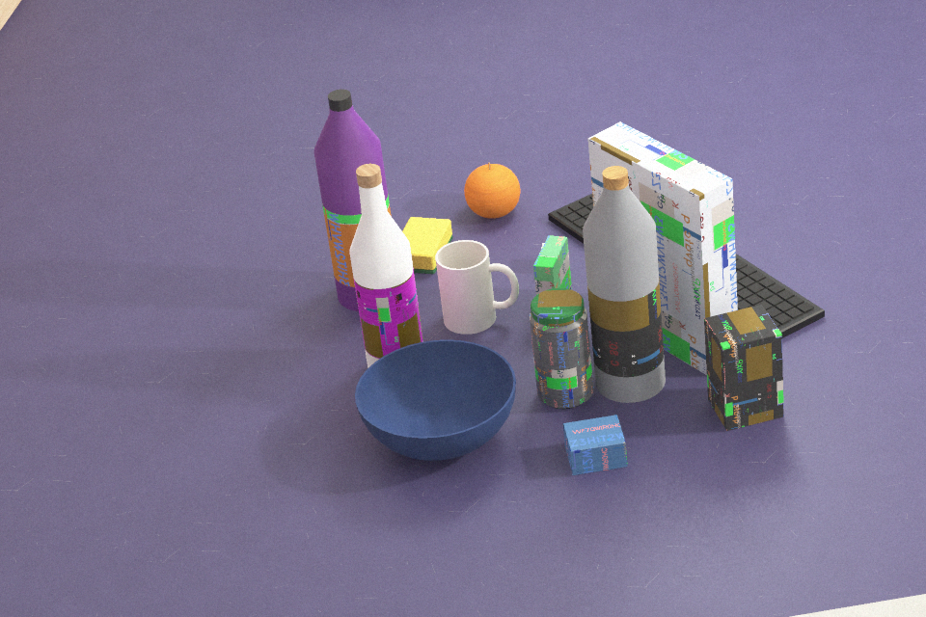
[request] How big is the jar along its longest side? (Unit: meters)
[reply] 0.15 m.
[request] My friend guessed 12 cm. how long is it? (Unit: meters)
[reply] 0.15 m.
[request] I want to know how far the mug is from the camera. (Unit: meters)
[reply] 2.9 m.
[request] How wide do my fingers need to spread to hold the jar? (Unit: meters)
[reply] 0.07 m.
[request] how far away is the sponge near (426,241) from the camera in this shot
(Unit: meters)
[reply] 3.08 m.
